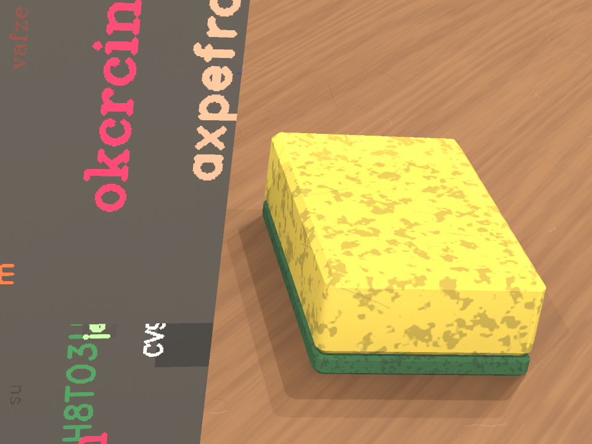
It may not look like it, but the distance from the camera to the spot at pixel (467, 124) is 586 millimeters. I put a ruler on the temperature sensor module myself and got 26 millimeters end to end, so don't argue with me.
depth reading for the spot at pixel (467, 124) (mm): 586
